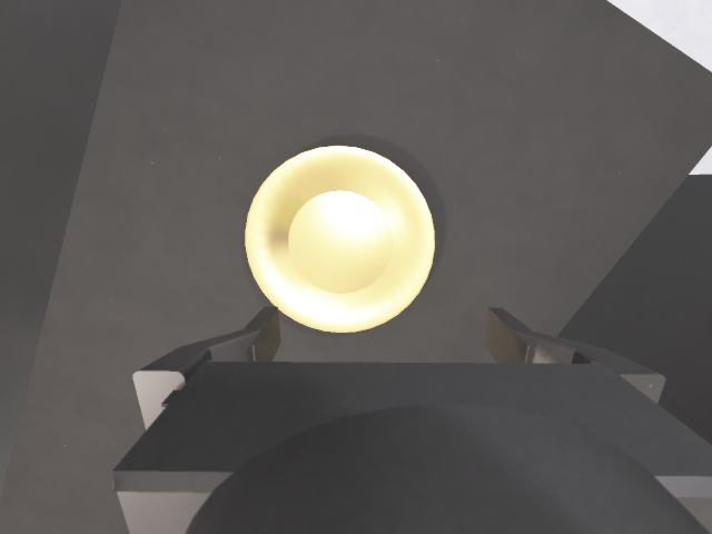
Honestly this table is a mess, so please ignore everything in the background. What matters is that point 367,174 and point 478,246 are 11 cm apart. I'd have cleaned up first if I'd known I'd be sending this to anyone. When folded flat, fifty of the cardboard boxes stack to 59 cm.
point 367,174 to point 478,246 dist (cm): 11
